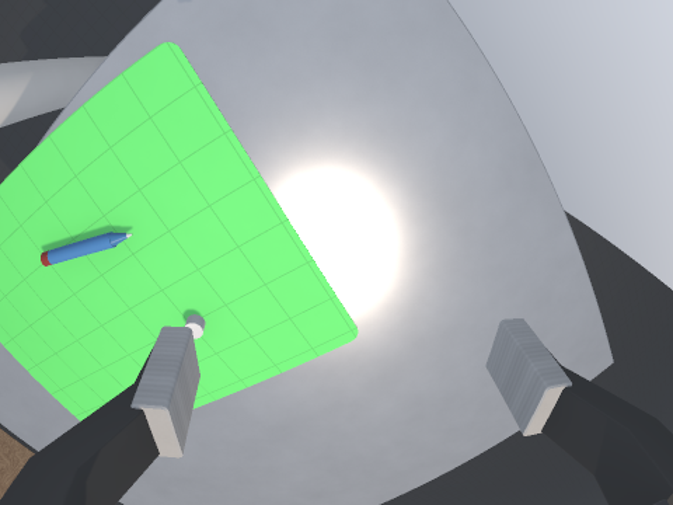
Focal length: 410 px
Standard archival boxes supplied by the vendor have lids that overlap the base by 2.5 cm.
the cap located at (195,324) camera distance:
35.5 cm.
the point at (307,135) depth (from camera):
30.7 cm.
